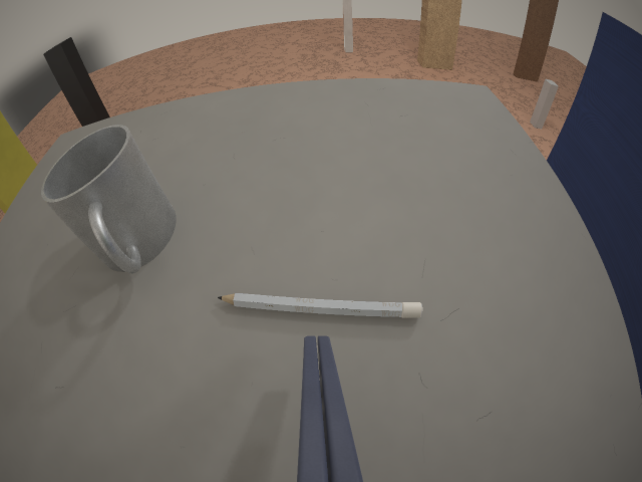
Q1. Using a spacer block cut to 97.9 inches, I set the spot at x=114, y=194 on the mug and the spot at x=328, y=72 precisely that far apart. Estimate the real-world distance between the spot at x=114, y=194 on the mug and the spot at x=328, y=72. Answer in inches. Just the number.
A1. 97.9

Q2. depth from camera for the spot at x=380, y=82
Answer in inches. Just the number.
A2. 15.6

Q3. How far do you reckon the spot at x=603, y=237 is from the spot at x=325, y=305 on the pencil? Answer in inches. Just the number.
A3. 21.3

